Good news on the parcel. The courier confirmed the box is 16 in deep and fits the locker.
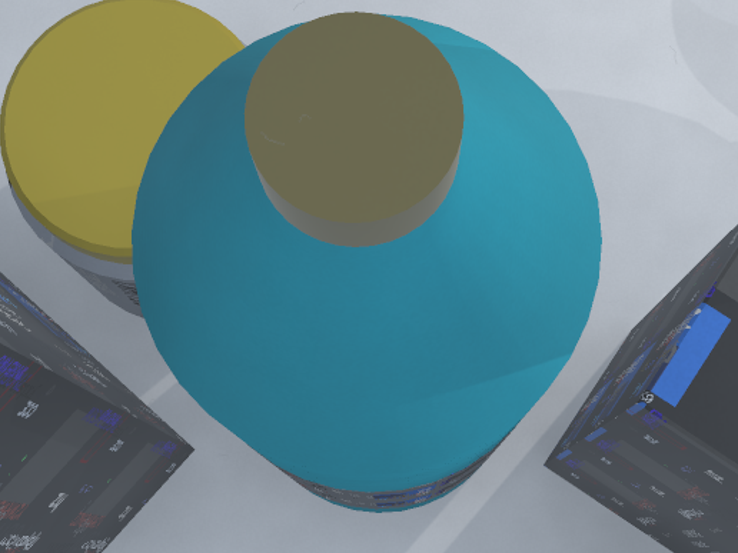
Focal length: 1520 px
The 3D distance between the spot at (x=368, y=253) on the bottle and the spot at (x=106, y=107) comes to 8.4 in.
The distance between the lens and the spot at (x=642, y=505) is 17.3 in.
